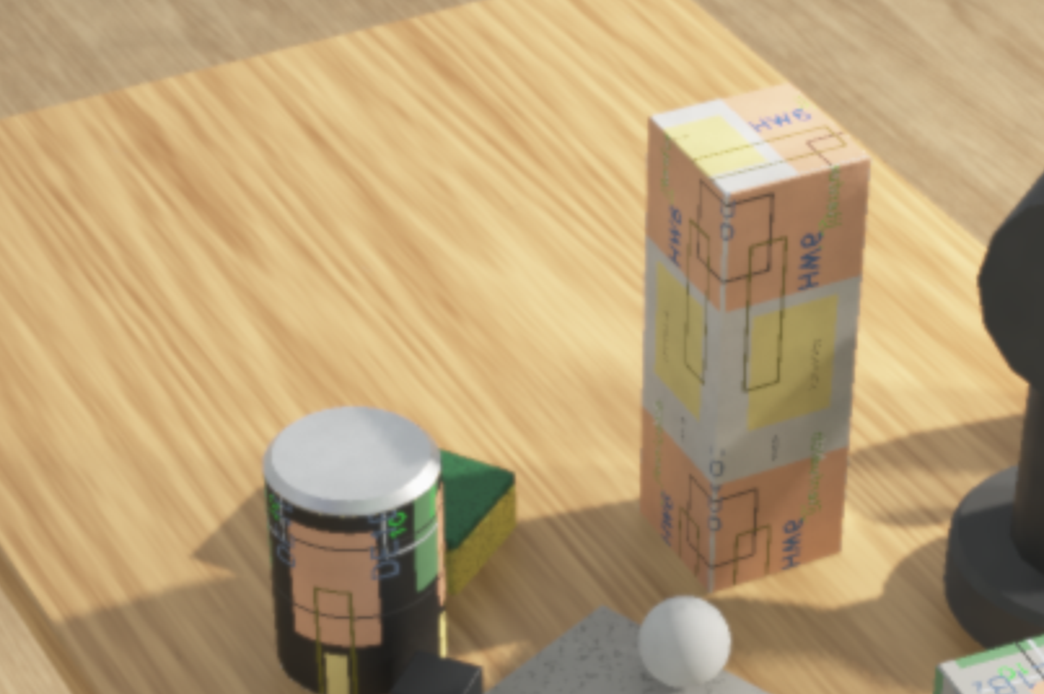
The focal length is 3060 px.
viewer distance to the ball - 4.3 feet.
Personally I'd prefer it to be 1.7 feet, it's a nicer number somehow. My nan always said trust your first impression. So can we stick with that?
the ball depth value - 4.3 feet.
